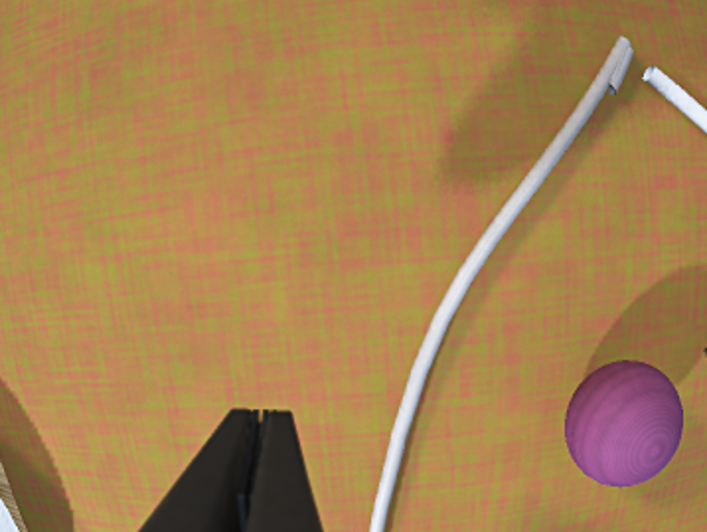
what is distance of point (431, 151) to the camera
140 mm or so.
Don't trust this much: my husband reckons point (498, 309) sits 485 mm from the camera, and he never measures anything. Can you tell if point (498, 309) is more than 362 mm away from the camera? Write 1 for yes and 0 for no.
0
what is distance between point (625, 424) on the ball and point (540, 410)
Around 38 mm, point to point.
